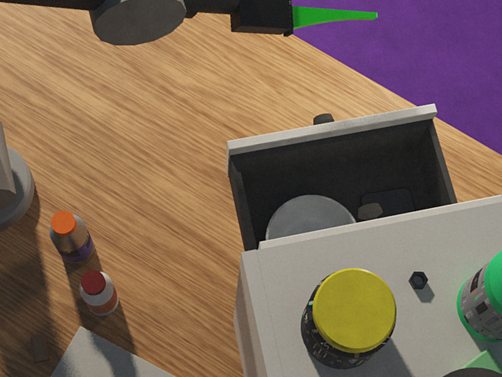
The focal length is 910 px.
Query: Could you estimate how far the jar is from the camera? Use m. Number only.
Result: 0.791
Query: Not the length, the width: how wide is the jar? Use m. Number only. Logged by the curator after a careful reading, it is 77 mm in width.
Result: 0.077
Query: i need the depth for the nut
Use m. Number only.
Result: 0.903
